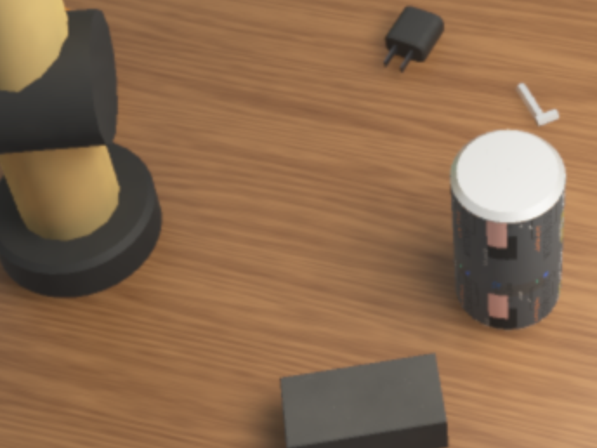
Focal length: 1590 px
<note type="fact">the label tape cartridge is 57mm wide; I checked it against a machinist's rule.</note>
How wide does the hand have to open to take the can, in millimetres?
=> 63mm
